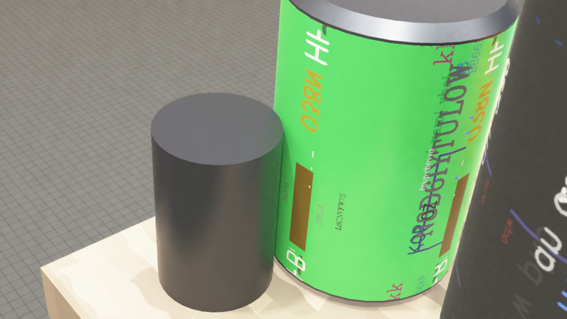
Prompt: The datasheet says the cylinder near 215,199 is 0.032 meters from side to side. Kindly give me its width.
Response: 0.032 meters, going by the figure you gave.

